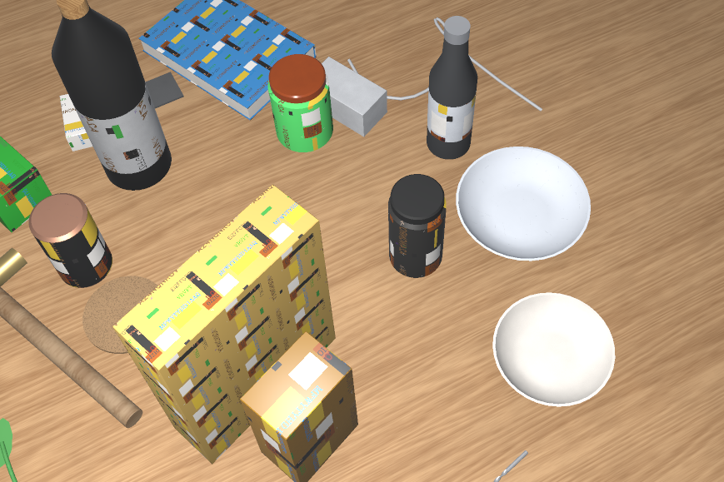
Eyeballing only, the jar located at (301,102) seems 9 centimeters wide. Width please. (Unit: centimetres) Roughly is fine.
about 7 centimeters
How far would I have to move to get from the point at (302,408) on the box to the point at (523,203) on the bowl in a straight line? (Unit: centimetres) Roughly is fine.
about 45 centimeters
